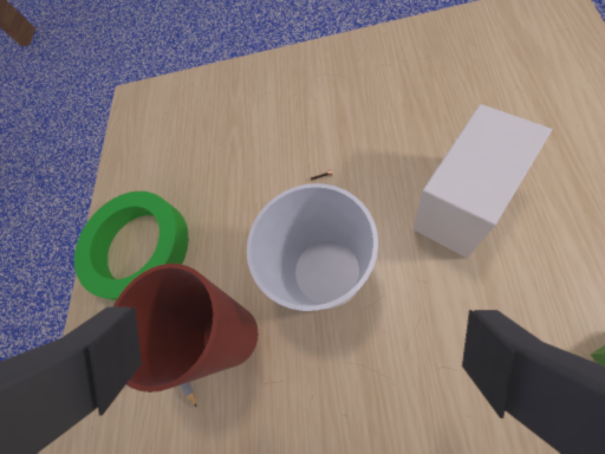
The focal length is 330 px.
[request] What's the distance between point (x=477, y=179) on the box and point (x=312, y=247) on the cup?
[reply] Approx. 14.5 centimeters
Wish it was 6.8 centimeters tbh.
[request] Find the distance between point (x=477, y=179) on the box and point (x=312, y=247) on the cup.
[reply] Approx. 14.5 centimeters
